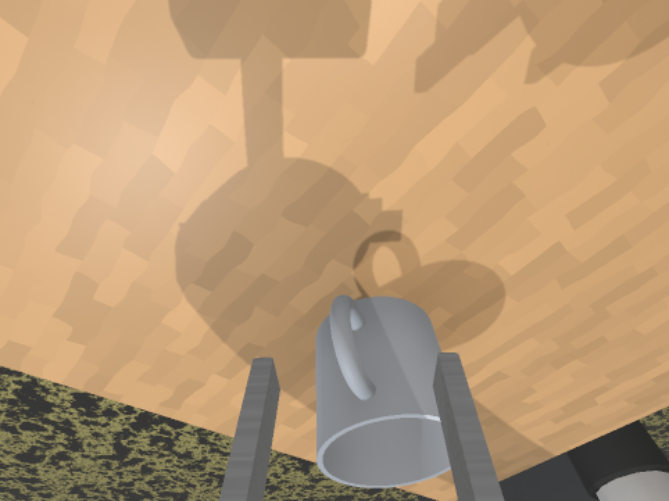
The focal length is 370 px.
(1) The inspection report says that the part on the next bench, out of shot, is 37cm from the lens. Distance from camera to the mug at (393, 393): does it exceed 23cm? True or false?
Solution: false
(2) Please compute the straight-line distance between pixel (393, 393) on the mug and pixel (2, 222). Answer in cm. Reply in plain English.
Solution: Roughly 21cm in a straight line.
